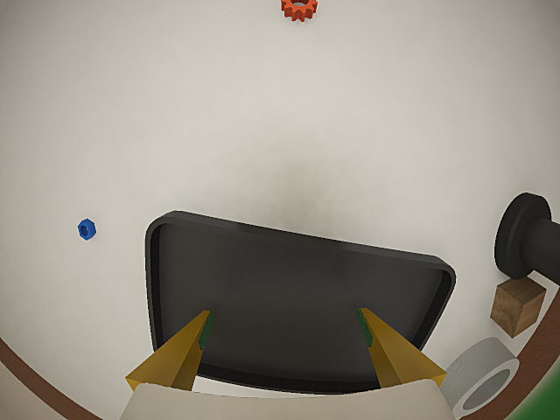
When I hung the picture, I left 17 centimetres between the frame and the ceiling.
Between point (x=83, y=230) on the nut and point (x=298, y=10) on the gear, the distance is 25 centimetres.
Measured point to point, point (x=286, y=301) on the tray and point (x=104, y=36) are 28 centimetres apart.
